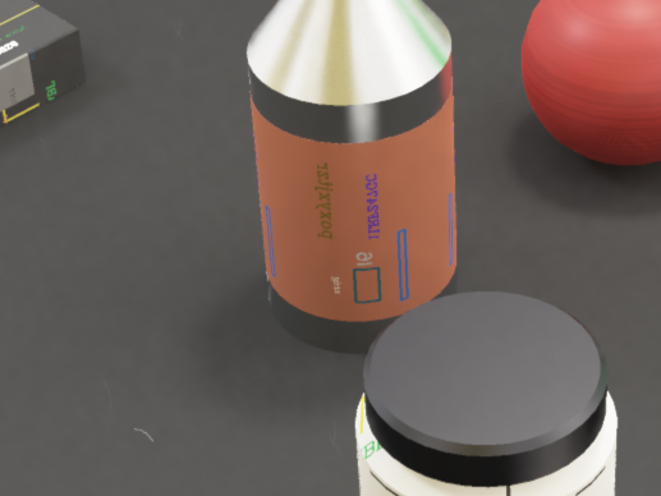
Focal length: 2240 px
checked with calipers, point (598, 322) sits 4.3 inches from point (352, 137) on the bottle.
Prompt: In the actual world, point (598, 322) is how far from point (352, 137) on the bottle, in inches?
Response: 4.3

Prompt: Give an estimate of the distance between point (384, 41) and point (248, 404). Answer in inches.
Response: 4.7

